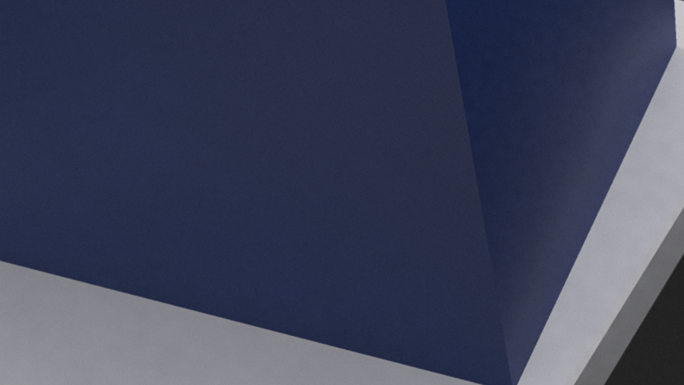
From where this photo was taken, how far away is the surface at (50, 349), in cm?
72.7 cm
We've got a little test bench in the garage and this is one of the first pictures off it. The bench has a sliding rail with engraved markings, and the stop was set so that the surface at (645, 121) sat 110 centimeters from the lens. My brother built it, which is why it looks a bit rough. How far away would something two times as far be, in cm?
220 cm
